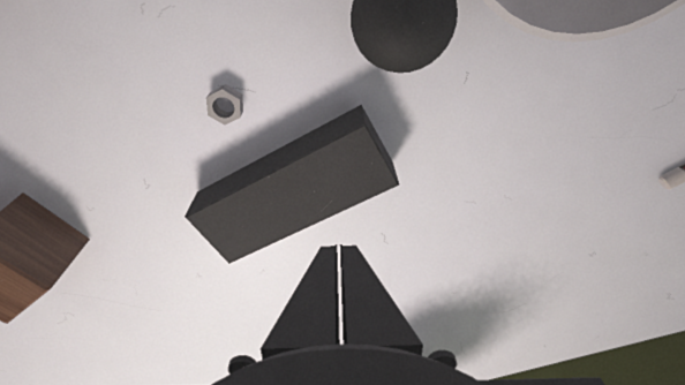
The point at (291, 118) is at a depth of 8 inches.
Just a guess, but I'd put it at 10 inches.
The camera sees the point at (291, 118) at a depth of 8 inches.
